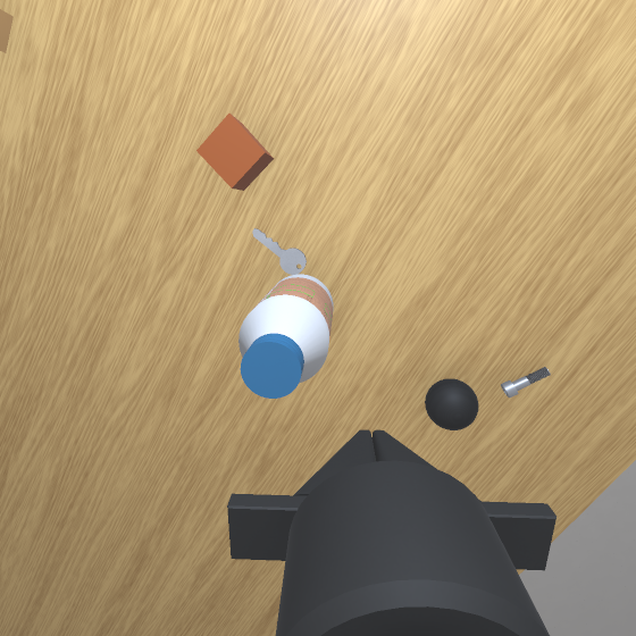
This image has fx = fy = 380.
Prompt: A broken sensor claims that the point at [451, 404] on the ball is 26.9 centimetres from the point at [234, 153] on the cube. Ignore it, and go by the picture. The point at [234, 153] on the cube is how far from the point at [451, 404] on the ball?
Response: 23.2 centimetres.

